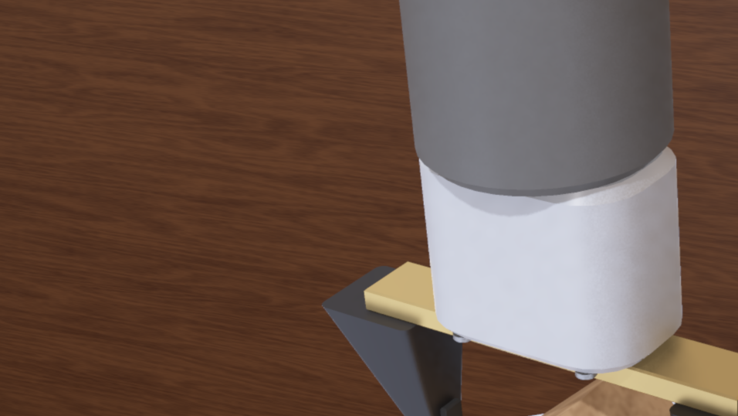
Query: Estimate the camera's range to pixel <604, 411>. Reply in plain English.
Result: Roughly 0.419 m.
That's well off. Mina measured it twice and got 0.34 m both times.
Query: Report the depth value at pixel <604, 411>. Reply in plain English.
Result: 0.34 m.
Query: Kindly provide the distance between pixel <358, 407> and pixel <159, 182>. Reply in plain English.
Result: Straight line: 0.454 m.
